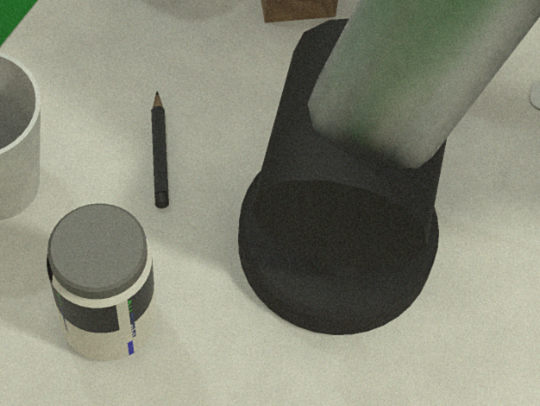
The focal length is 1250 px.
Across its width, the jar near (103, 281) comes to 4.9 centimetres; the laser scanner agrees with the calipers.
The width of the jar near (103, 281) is 4.9 centimetres.
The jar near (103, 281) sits 59.5 centimetres from the camera.
